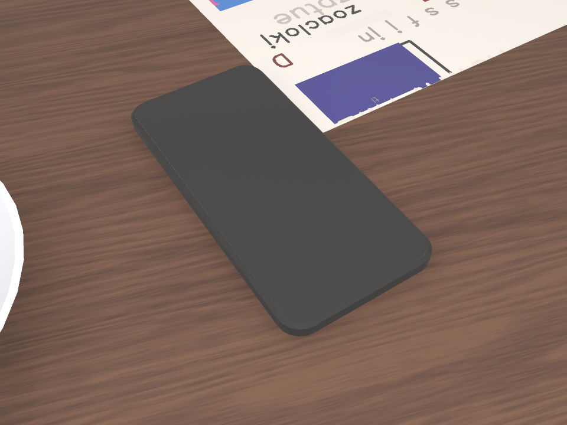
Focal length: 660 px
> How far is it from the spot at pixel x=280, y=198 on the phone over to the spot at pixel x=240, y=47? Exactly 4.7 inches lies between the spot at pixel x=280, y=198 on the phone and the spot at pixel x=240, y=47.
The stated value is 4.7 inches.
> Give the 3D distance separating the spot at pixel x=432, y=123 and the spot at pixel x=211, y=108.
It comes to 4.2 inches.
